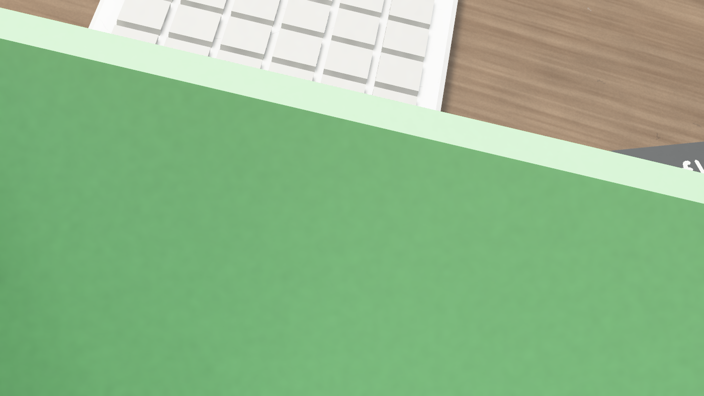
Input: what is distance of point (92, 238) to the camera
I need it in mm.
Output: 248
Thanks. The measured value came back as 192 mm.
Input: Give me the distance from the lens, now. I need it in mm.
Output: 192
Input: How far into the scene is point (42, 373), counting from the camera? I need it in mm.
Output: 216
